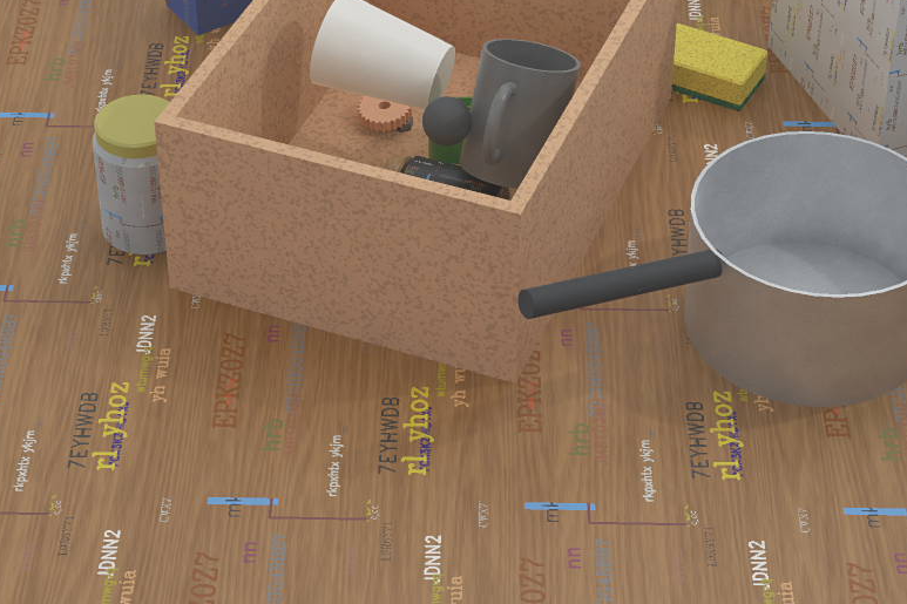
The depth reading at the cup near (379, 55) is 1.94 metres.
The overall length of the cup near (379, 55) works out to 0.12 metres.
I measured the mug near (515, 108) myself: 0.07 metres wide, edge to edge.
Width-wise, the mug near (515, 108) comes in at 0.07 metres.
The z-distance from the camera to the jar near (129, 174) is 1.91 metres.
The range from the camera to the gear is 2.08 metres.
